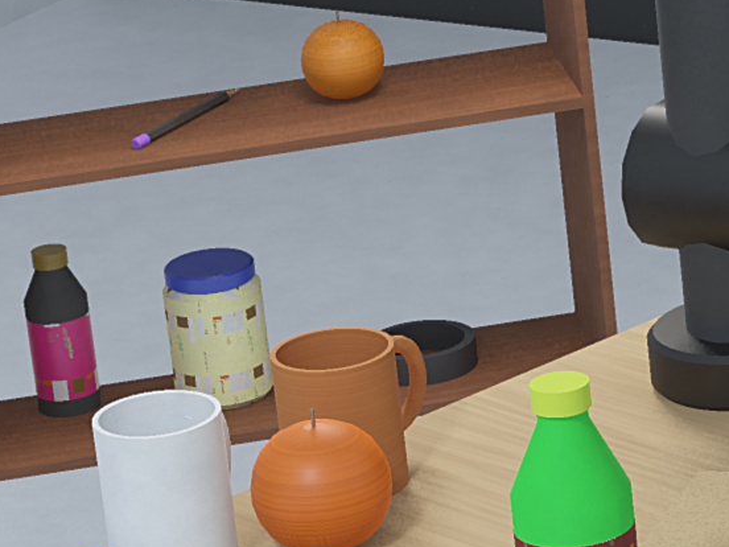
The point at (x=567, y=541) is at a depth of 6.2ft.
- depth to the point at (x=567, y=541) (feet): 6.2
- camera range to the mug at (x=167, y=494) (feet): 6.8
